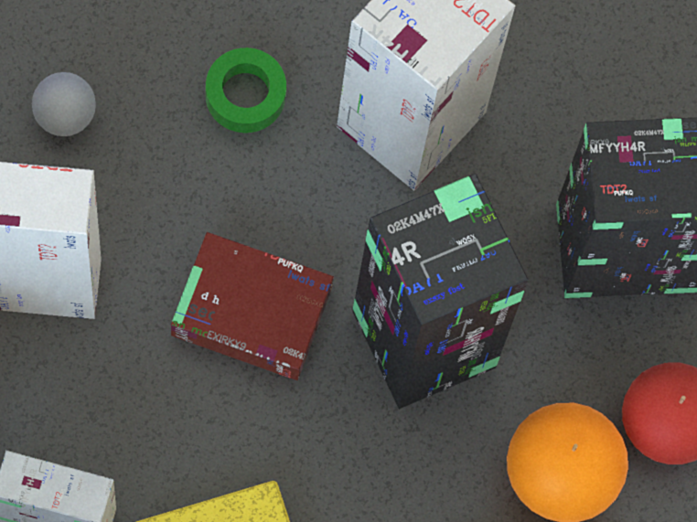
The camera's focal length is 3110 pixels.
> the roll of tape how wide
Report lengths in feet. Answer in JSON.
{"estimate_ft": 0.2}
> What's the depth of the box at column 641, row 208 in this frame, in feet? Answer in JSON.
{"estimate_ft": 6.2}
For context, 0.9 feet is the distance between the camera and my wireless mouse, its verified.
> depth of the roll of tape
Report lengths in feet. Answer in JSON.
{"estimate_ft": 6.9}
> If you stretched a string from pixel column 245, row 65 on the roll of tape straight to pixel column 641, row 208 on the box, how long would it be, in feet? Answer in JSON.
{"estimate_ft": 1}
